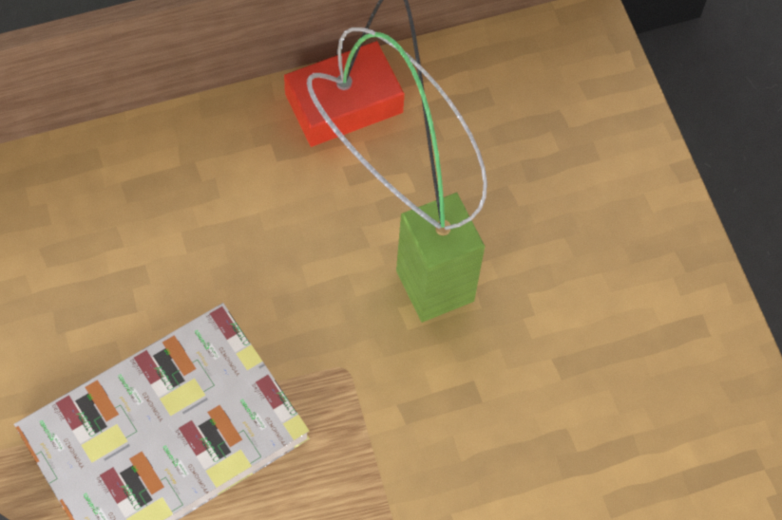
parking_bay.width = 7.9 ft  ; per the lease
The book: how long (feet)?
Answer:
Along its longest axis, the book measures 0.8 ft.
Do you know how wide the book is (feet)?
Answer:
The span of the book from edge to edge is 0.6 ft.
